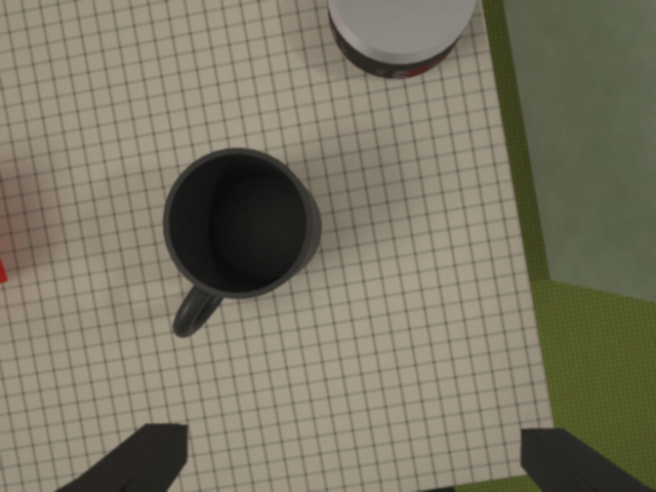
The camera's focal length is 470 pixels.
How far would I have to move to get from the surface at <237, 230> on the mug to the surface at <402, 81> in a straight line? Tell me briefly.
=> approx 0.141 m
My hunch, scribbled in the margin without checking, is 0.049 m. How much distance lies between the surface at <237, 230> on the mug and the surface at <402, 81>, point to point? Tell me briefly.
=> Somewhere around 0.141 m.
